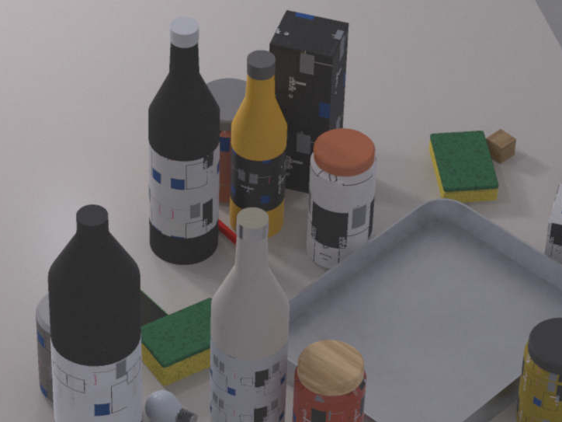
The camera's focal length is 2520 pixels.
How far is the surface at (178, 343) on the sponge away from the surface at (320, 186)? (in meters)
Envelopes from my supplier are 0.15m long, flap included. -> About 0.23m
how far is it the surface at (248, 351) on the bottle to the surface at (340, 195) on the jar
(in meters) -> About 0.3m
